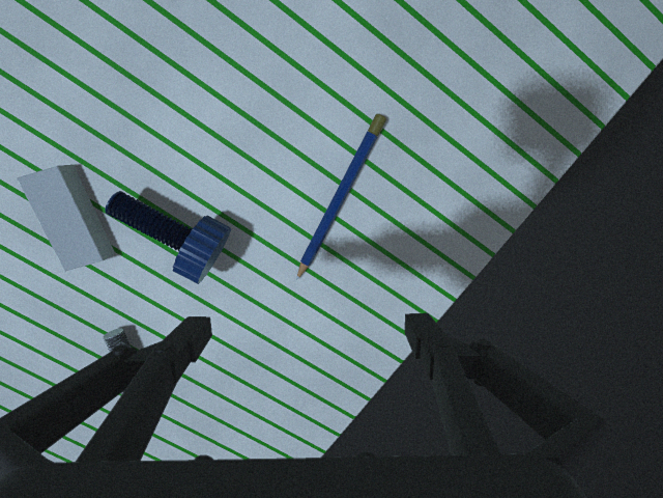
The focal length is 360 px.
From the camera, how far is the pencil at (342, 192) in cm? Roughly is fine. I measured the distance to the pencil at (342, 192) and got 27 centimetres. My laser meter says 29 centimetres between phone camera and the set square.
27

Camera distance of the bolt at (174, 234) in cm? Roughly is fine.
25

